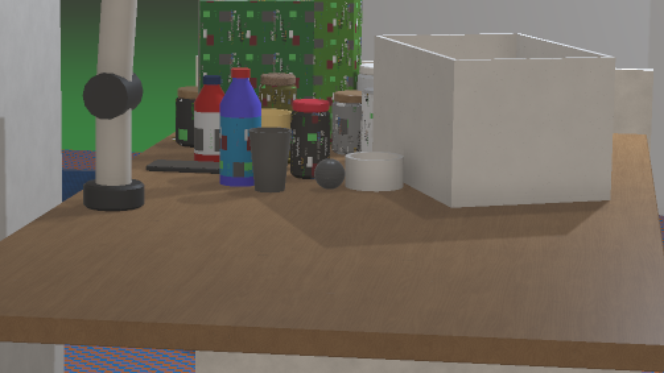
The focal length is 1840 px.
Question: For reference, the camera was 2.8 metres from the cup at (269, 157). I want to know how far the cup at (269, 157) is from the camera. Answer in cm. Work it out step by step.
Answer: Distance ≈ 280.0 cm (from the question)
So the depth is 280.0 cm.
